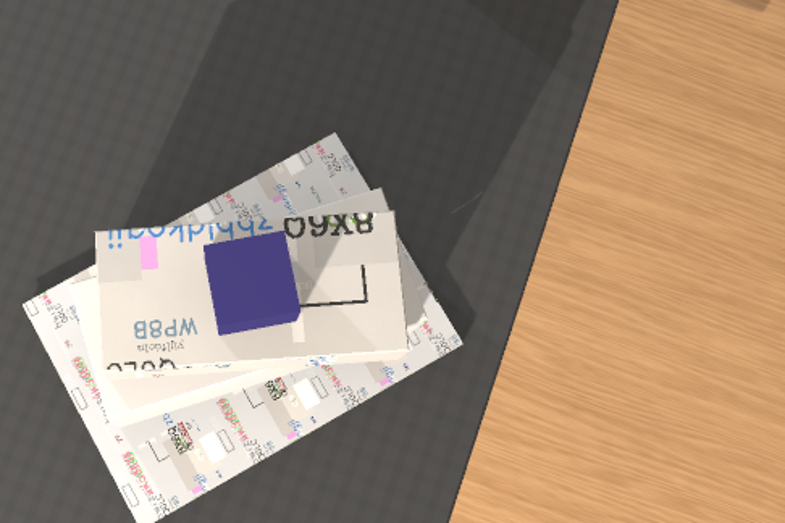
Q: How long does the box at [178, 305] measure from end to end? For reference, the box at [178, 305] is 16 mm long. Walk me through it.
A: 16 mm can't be right, so I'll go by the picture.
Depth ~ 69.7 cm
Endpoints: (99, 306), (402, 284)
Size in pixels = sqrt((402 - 99)**2 + (306 - 284)**2) = 304 px
Focal length ~ 1360 px
Real size = depth * size in pixels / focal length = 69.7 * 304 / 1360 = 15.6 cm
